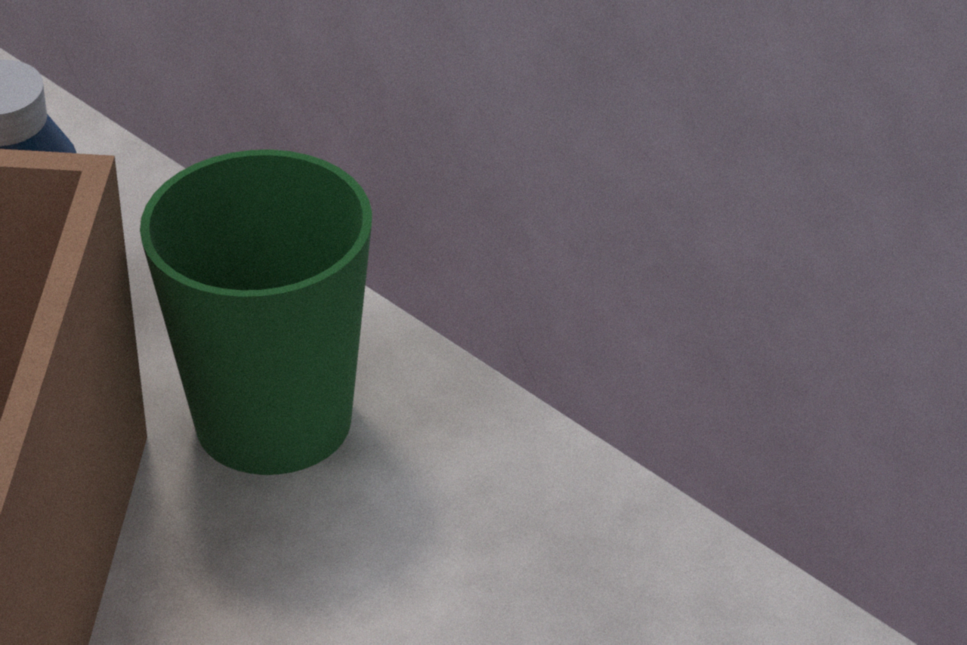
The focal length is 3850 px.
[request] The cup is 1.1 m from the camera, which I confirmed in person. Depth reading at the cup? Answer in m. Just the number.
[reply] 1.1
